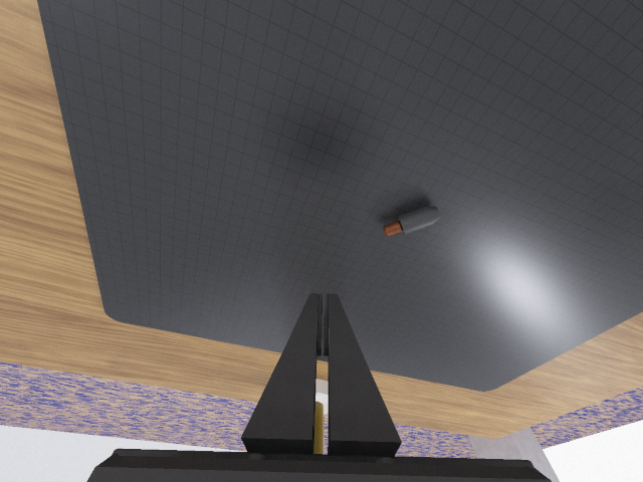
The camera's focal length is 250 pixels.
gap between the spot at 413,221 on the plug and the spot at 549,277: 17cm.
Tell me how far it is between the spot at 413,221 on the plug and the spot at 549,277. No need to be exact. 17cm.
